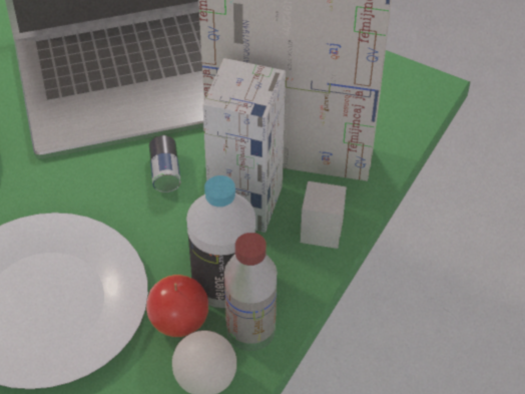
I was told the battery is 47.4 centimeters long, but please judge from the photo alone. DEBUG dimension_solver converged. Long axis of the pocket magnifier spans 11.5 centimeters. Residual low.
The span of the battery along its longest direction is 6.7 centimeters.
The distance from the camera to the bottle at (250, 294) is 103 centimeters.
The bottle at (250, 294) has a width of 4.9 centimeters.
